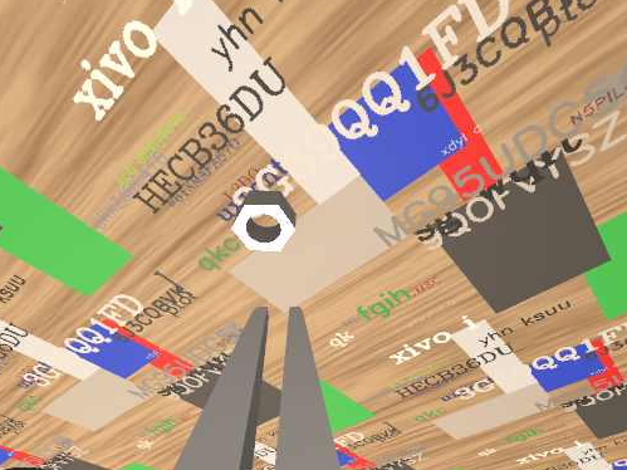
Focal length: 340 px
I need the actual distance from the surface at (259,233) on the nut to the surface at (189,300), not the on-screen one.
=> About 7.3 cm
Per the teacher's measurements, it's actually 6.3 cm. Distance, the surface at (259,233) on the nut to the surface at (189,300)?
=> 6.3 cm
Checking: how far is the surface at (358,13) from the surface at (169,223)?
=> About 10.9 cm
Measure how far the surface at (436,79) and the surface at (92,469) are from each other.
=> About 39.3 cm
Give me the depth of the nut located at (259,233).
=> About 14.6 cm
